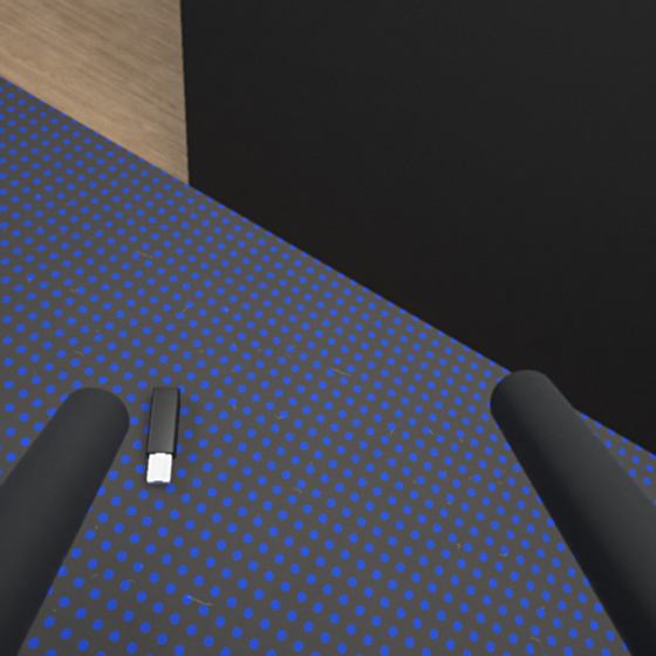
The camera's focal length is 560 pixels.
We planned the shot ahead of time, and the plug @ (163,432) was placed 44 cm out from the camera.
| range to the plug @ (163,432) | 44 cm. |
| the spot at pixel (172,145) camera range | 172 cm. |
